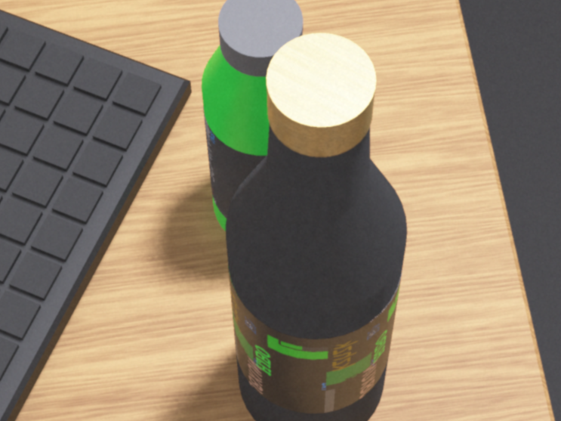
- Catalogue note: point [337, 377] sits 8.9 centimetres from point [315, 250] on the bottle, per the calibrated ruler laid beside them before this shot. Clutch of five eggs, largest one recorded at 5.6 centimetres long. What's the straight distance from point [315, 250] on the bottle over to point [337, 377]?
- Based on your figure, 8.9 centimetres.
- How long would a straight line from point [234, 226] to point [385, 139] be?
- 19.4 centimetres
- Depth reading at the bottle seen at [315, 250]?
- It's 46.5 centimetres away.
